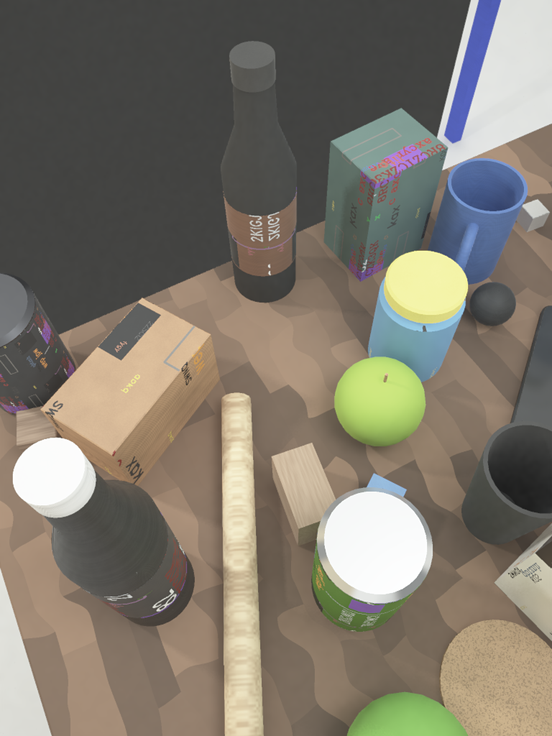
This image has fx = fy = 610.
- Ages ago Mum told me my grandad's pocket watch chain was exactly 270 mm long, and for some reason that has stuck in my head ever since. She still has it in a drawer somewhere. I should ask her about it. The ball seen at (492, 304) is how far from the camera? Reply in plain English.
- It's roughly 536 mm from the lens.
